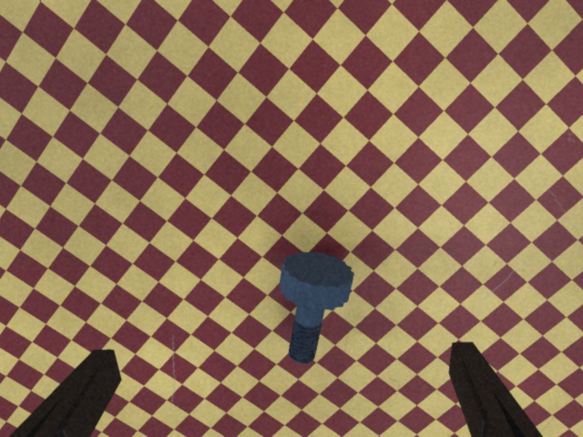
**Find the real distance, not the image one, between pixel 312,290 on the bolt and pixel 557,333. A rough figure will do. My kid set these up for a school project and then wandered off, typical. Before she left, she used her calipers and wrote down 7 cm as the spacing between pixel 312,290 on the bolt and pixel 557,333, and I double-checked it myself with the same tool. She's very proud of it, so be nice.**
7 cm

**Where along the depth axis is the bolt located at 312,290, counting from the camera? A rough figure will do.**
~10 cm

